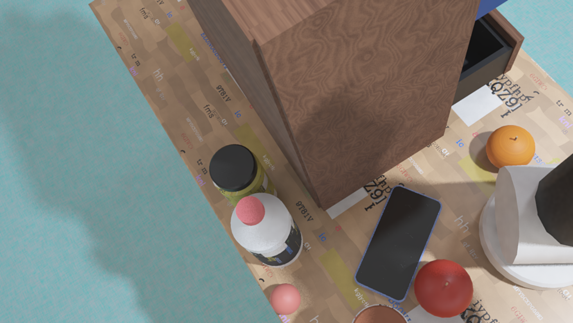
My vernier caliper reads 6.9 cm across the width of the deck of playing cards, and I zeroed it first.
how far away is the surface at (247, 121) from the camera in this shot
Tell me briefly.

It's 81.4 cm away.

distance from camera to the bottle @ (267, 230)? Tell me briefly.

I'd estimate 60.1 cm.

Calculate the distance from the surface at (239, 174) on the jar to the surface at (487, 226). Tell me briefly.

~31.5 cm

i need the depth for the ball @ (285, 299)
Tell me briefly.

67.4 cm or so.

